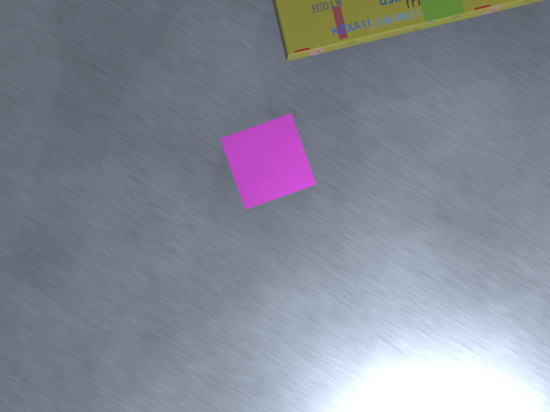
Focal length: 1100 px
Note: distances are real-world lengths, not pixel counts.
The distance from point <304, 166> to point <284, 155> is 13mm.
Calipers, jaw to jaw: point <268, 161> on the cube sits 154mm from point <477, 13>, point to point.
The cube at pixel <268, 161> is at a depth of 637mm.
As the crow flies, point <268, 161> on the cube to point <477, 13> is 154mm.
